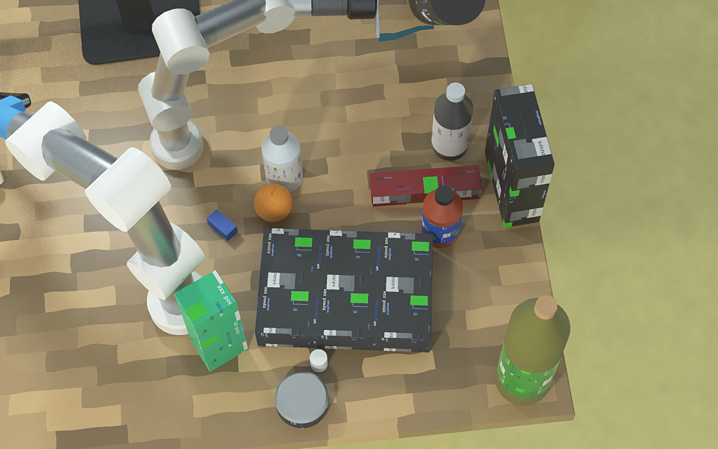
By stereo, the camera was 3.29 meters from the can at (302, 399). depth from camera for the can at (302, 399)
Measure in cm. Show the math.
Depth = 329.0 cm, as given
Answer: 329.0 cm
